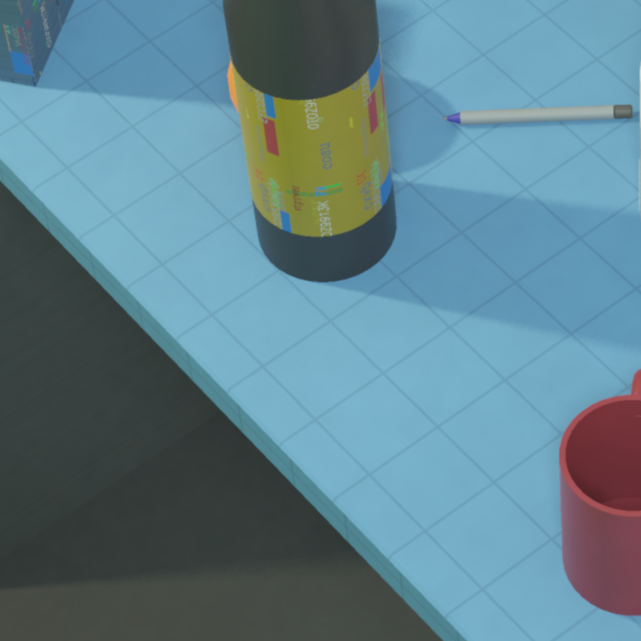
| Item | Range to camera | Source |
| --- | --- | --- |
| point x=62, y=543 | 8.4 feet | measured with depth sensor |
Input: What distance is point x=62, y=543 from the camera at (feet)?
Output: 8.4 feet
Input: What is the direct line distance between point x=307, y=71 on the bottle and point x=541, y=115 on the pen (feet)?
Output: 0.7 feet
